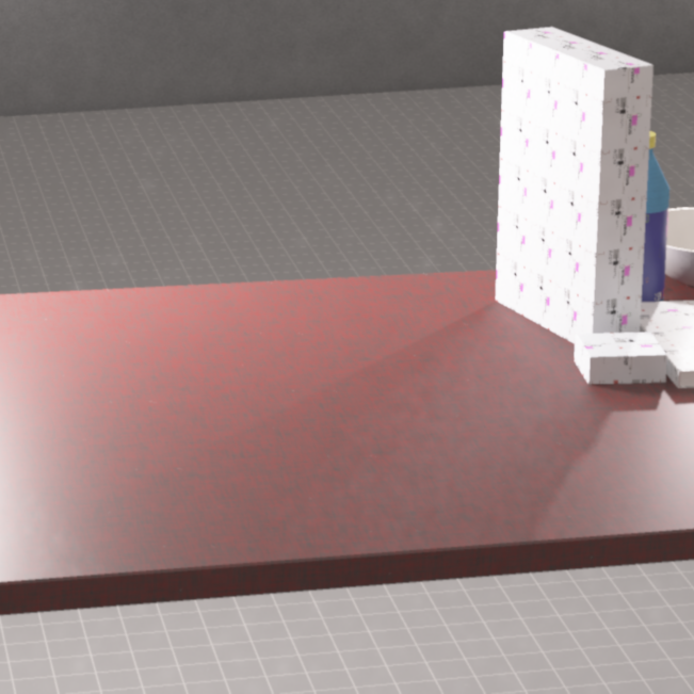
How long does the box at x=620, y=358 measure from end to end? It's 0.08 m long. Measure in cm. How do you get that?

Real size = 8.0 cm (as stated)
There's nothing to calculate: the length is 8.0 cm.
